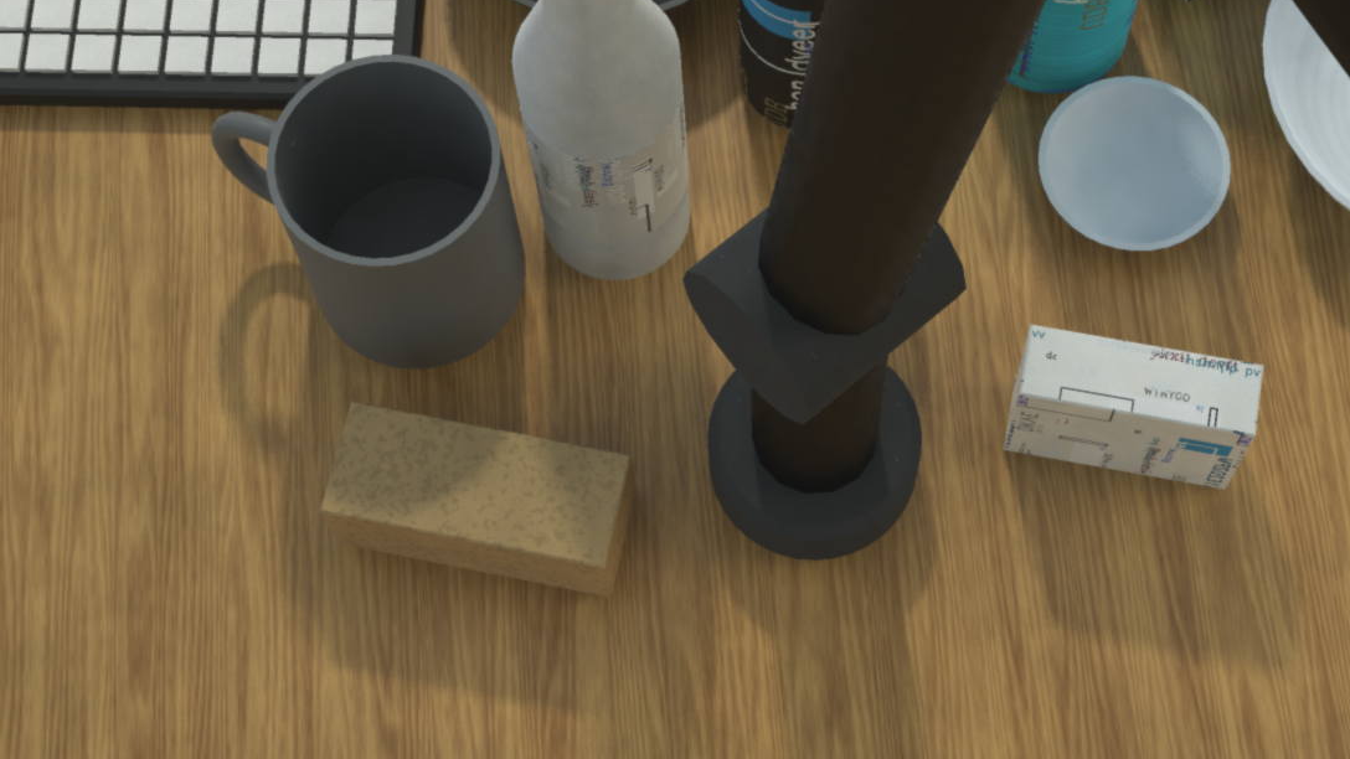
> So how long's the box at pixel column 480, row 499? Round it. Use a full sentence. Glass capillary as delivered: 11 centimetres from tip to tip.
The true length of the box at pixel column 480, row 499, not its pixel size, is 11 centimetres.
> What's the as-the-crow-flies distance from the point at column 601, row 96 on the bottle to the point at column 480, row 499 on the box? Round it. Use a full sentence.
Measured in 3D, the distance from the point at column 601, row 96 on the bottle to the point at column 480, row 499 on the box is 16 centimetres.
